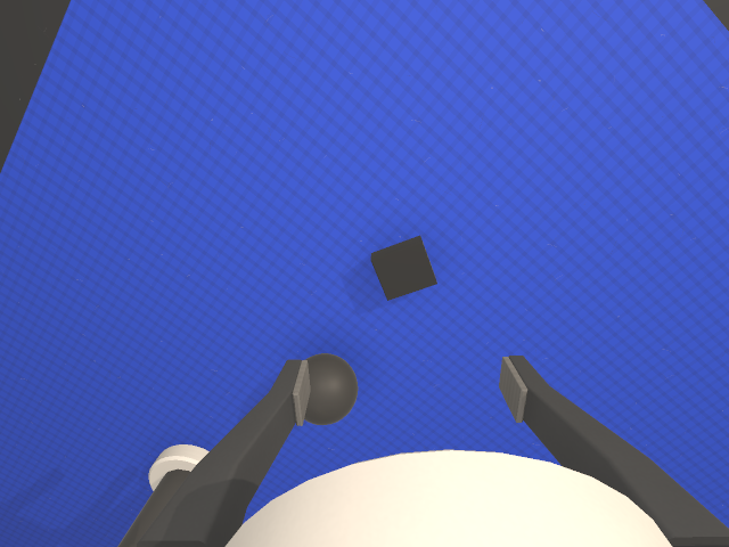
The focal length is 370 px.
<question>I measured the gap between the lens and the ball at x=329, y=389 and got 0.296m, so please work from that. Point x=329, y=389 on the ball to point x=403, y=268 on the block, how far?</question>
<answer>0.113m.</answer>
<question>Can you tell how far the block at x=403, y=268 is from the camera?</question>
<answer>0.29m.</answer>
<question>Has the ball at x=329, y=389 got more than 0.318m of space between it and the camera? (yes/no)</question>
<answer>No.</answer>
